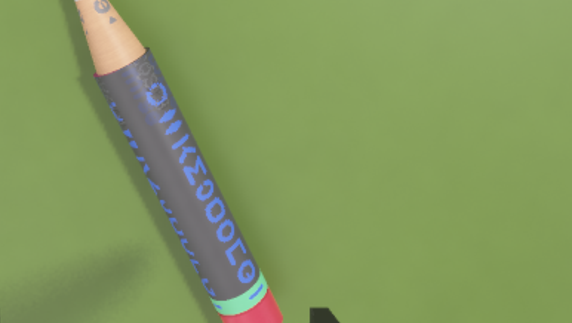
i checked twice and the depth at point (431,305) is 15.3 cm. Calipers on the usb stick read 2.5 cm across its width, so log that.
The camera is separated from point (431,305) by 15.3 cm.
